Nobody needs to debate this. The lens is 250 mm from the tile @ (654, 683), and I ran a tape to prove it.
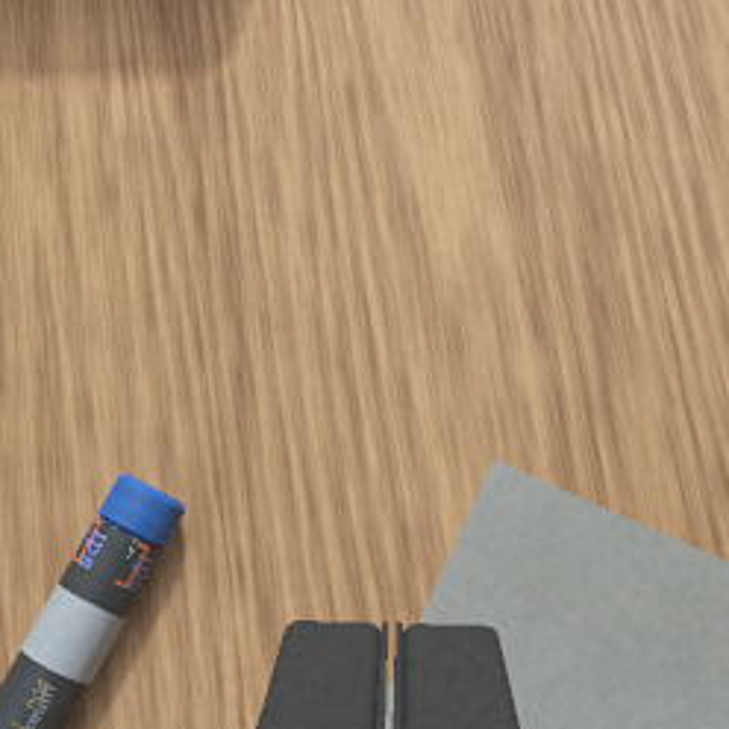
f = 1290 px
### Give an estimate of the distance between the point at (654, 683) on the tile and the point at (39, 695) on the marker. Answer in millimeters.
122 mm

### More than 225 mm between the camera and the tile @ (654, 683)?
yes

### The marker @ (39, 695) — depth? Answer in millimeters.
263 mm

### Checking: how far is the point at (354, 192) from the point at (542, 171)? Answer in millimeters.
43 mm

